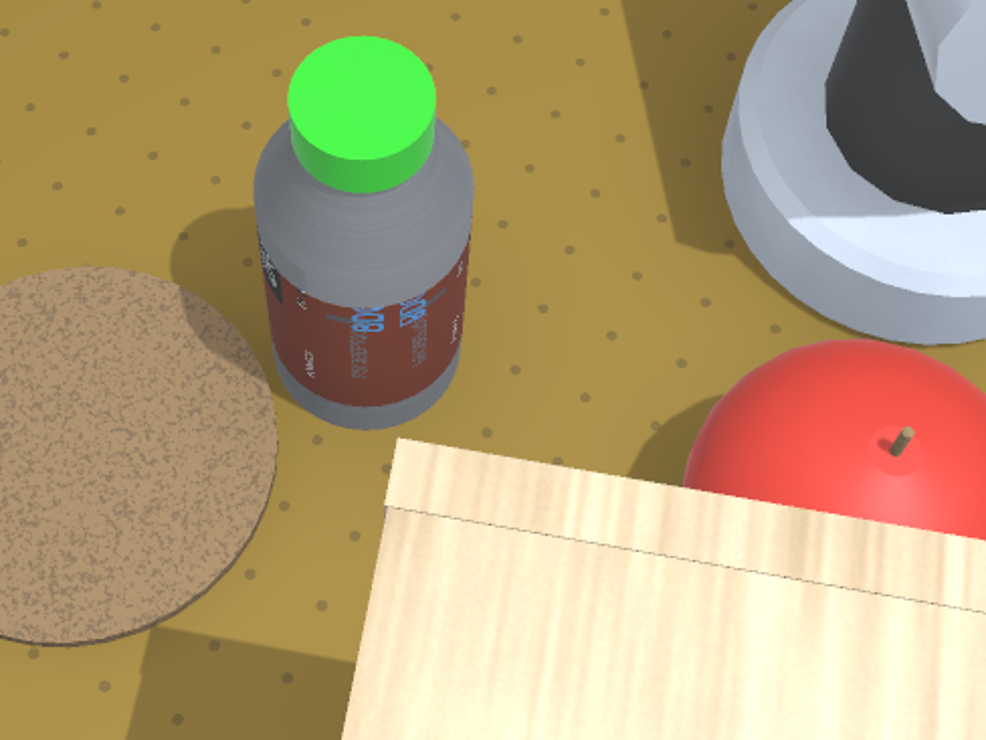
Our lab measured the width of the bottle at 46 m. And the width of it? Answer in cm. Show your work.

46 m can't be right, so I'll go by the picture.
Depth ≈ 38.6 cm
Endpoints: (259, 233), (469, 233)
Span in pixels = 469 - 259 = 210 px
Focal length ≈ 1780 px
True span = depth · span in pixels / focal length = 38.6 · 210 / 1780 = 4.6 cm
